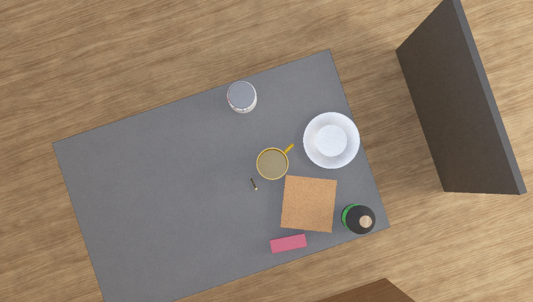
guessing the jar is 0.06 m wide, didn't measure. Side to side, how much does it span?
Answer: Roughly 0.08 m.
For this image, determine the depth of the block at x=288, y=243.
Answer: Approximately 2.54 m.
